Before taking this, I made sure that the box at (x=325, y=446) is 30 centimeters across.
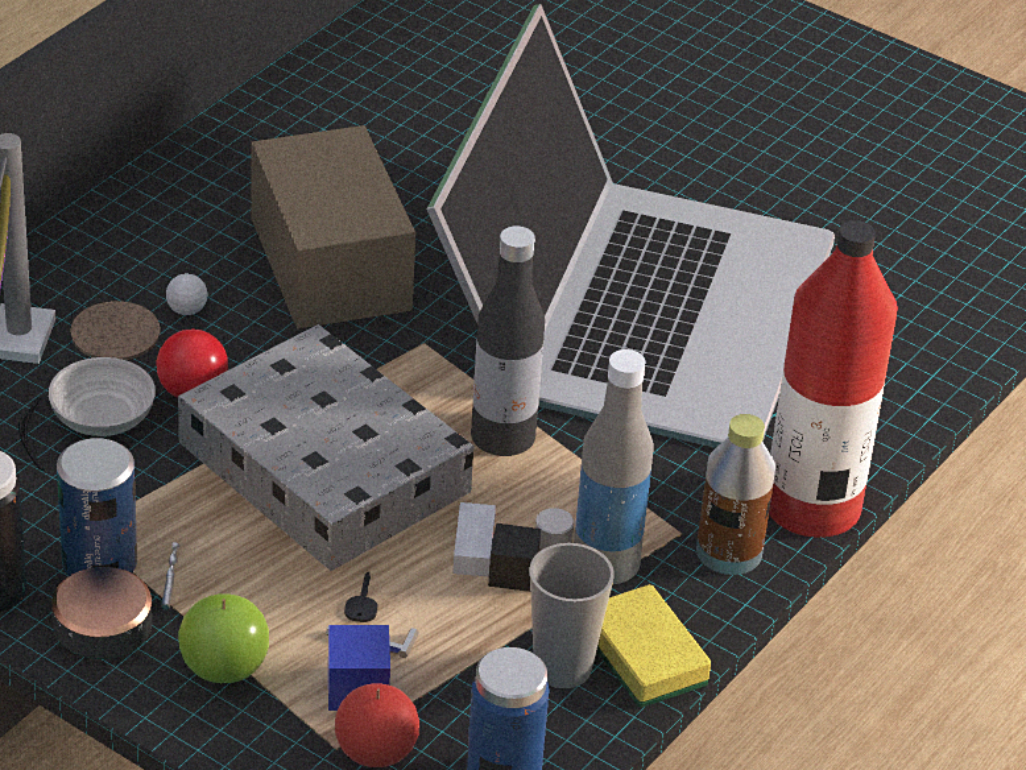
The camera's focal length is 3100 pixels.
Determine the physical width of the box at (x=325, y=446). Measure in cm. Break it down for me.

True size: about 30.0 cm (your figure)
No estimate is needed, so the answer is 30.0 cm.
